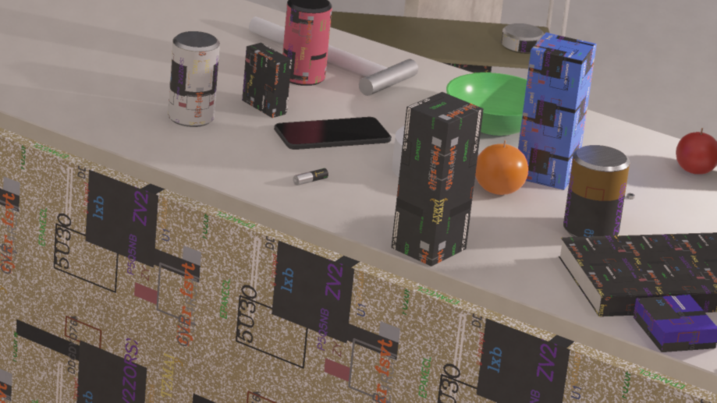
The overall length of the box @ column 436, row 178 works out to 0.22m.
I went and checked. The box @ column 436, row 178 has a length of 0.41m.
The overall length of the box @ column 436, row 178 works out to 0.41m.
